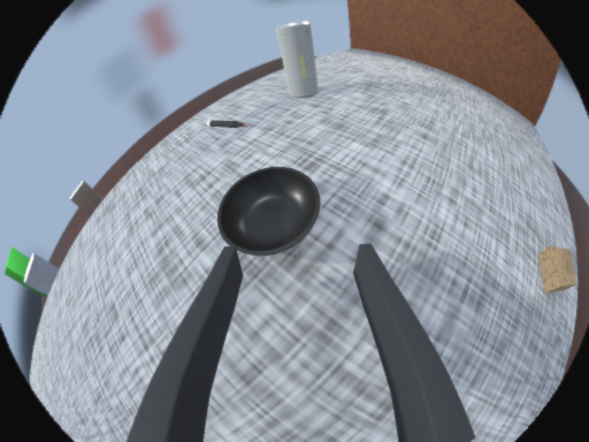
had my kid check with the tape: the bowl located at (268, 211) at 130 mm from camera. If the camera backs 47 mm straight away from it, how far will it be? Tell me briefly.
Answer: It works out to 177 mm.
